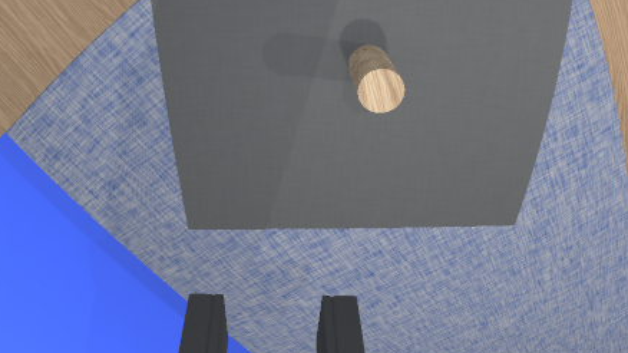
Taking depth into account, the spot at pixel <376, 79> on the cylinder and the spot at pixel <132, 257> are 580 mm apart.
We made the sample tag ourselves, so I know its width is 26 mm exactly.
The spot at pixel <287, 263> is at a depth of 515 mm.
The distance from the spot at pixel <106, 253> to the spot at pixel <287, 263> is 351 mm.
